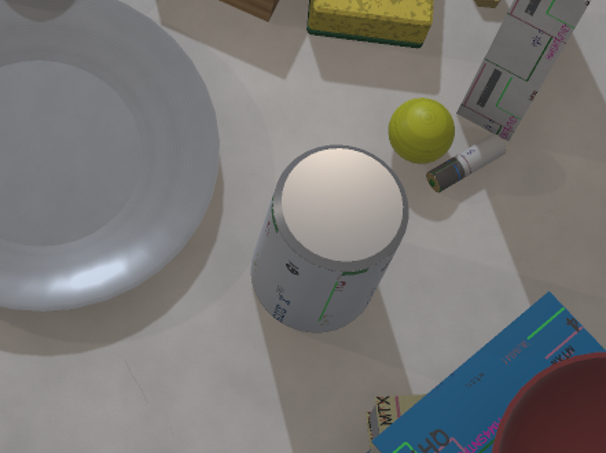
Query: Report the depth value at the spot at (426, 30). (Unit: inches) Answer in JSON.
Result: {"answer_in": 47.2}
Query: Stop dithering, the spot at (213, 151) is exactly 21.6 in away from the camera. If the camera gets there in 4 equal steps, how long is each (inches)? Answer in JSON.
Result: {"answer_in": 5.4}
